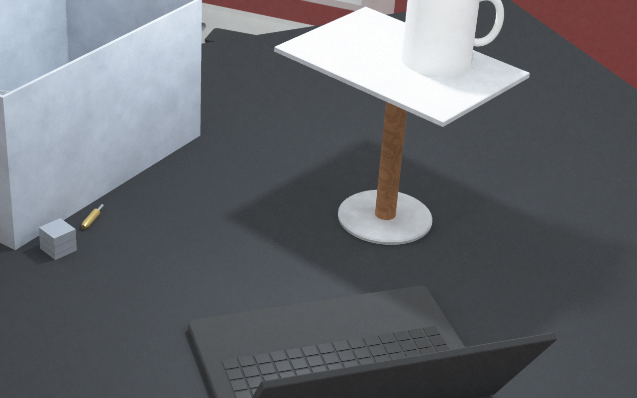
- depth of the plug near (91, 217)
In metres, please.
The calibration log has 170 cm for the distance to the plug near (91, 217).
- Depth: 1.7 m.
